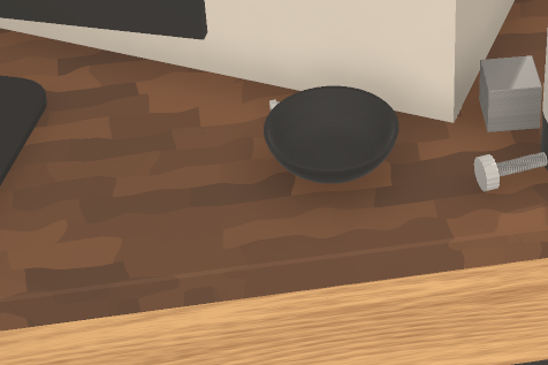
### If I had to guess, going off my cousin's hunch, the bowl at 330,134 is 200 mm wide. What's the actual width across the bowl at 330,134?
Roughly 91 mm.

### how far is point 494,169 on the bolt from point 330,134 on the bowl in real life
Roughly 128 mm.

